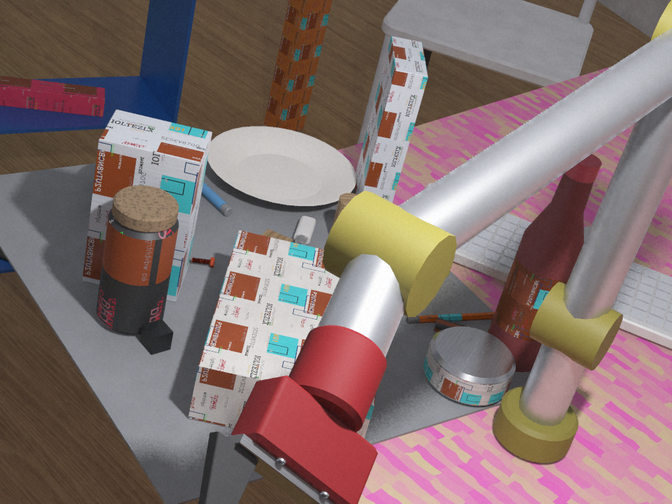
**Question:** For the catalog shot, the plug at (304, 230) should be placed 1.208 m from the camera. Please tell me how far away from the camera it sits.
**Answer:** around 1.281 m

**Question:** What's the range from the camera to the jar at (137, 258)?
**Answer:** around 1.035 m

